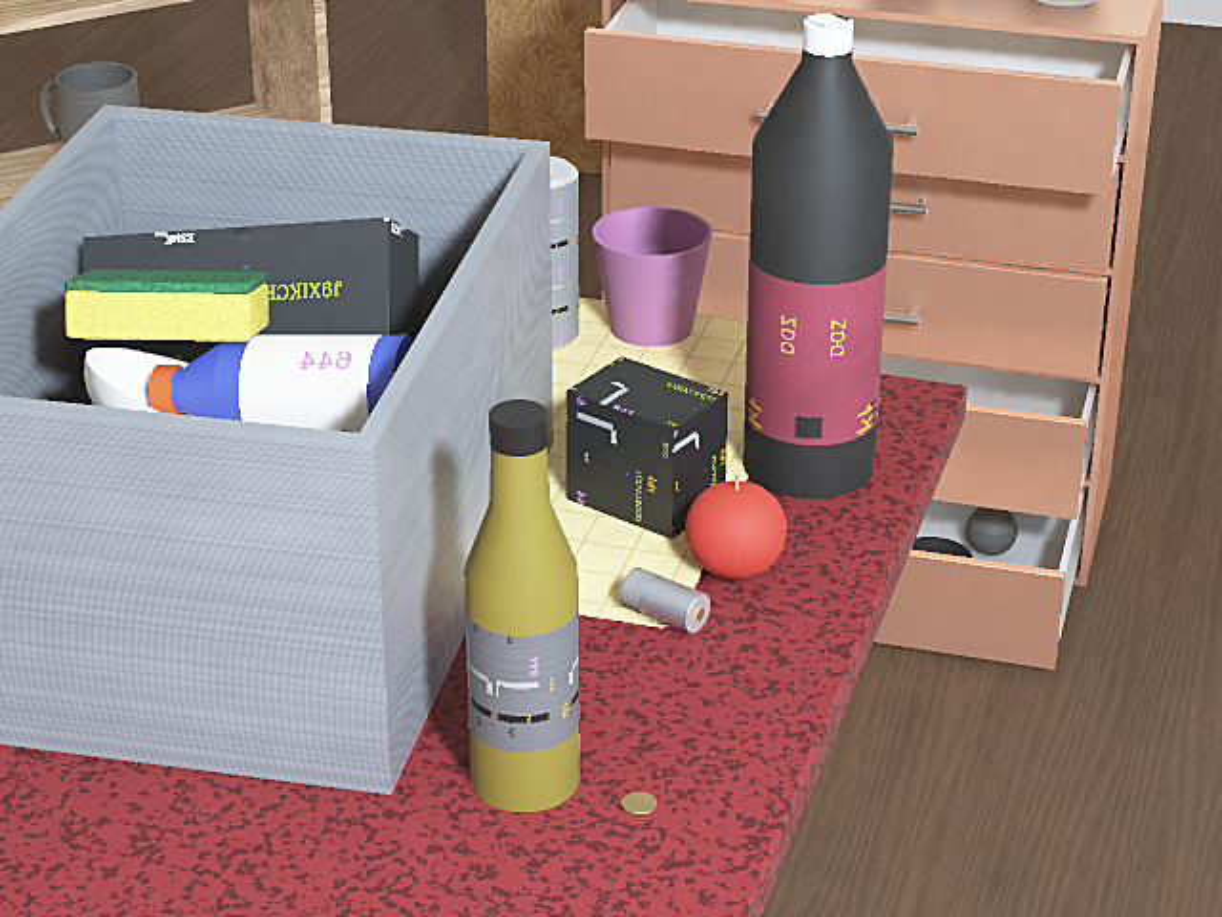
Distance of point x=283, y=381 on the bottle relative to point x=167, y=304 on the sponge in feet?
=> ~0.3 ft
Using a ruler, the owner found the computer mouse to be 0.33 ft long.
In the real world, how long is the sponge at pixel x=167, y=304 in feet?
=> ~0.4 ft
